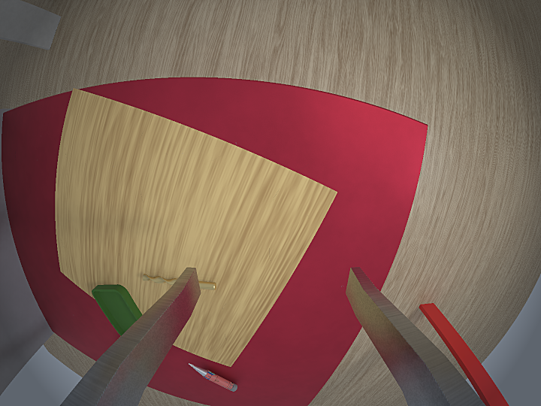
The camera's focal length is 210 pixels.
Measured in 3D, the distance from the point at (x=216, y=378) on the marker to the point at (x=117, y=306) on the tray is 23 cm.
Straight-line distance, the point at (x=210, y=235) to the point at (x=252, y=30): 104.9 cm.
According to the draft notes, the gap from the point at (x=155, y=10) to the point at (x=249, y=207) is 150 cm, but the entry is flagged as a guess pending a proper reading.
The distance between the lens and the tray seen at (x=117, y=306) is 28.2 cm.
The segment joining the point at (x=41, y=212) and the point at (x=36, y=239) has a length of 9.8 cm.
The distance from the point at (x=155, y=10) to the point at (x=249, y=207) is 139.5 cm.
